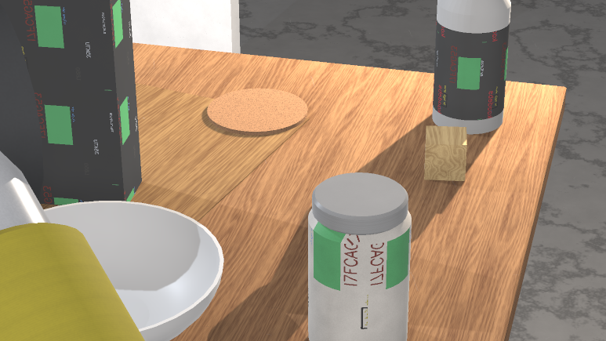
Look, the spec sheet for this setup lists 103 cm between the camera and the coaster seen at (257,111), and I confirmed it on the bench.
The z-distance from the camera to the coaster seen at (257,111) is 103 cm.
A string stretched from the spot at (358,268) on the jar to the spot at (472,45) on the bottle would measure 30 cm.
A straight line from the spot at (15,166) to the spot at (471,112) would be 68 cm long.
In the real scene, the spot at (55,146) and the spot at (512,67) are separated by 172 cm, point to point.
